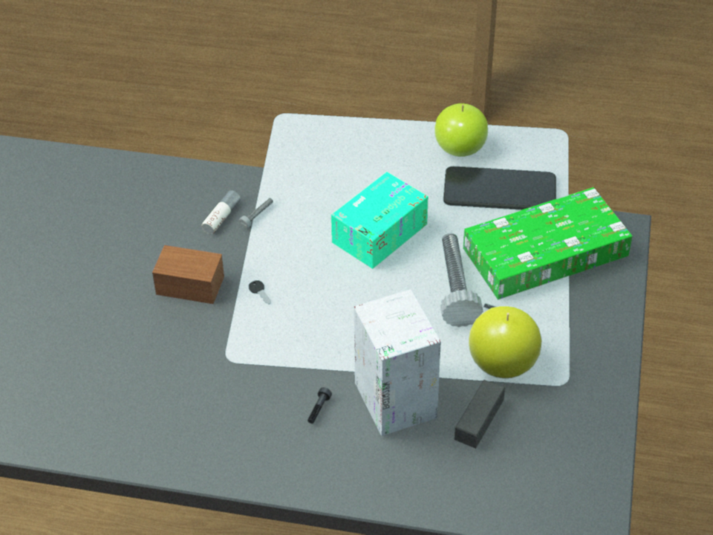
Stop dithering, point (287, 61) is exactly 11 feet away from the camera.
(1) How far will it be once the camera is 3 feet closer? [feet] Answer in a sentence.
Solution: That comes to 8 feet.
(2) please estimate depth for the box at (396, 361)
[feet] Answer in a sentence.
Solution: It's 4.6 feet away.
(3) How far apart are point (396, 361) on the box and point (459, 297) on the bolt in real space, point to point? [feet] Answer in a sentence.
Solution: It comes to 0.6 feet.
